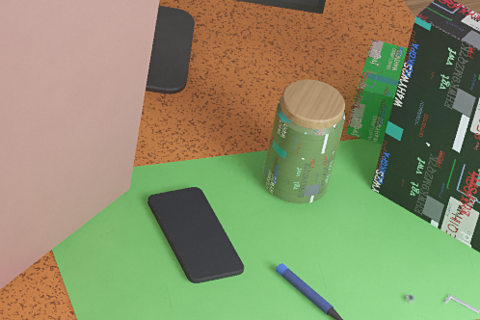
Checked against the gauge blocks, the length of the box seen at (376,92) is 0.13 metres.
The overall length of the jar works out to 0.16 metres.
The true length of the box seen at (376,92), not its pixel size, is 0.13 metres.
